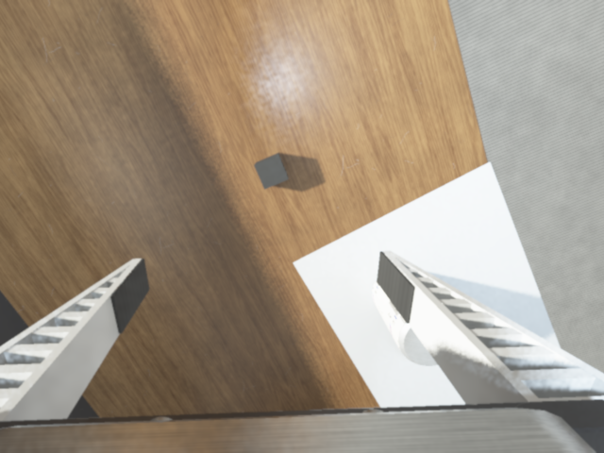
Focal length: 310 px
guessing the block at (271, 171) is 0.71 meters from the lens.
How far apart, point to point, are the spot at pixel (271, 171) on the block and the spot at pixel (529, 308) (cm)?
41.7 cm
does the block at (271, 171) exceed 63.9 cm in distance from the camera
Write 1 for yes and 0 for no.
0
